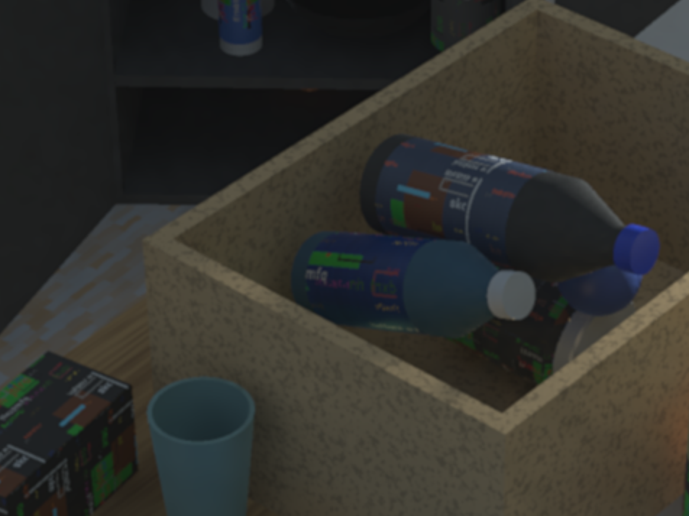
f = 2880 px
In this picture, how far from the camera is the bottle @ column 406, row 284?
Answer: approximately 6 ft
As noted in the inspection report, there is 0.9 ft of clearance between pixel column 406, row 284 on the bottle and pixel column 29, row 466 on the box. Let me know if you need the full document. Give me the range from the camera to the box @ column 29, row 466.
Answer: approximately 6.2 ft
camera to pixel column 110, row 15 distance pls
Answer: approximately 11.5 ft
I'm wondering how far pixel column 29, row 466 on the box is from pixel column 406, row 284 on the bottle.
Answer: 0.9 ft
